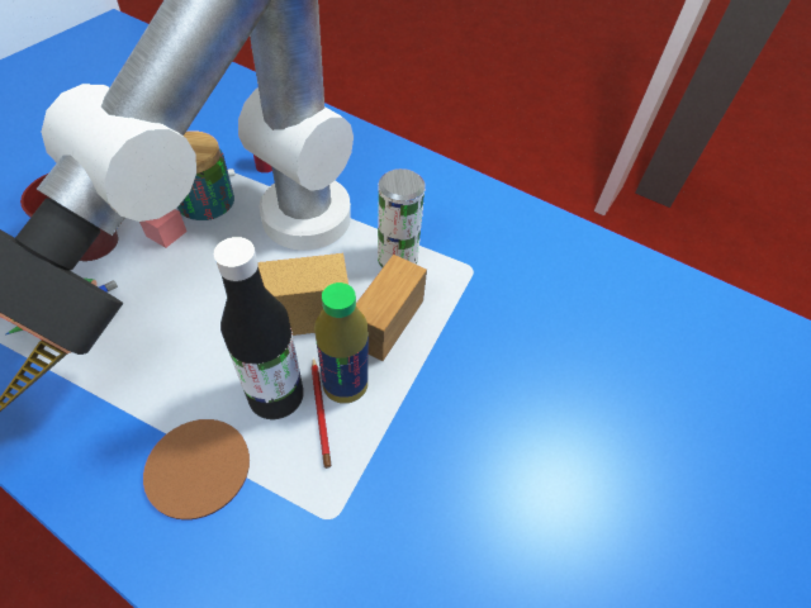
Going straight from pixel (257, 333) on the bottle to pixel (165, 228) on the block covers 0.323 meters.
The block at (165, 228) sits 0.707 meters from the camera.
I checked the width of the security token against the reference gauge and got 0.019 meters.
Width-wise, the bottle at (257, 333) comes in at 0.058 meters.
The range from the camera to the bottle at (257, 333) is 0.47 meters.
